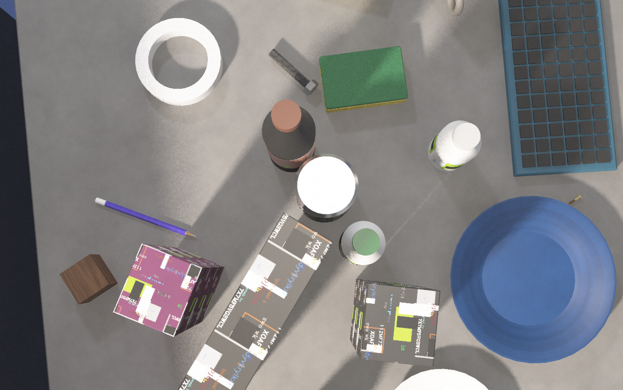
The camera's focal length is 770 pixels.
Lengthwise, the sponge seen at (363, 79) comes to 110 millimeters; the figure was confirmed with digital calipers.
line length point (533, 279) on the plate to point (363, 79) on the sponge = 345 millimeters.
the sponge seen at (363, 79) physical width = 75 millimeters.
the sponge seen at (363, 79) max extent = 110 millimeters.
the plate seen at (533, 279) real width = 213 millimeters.
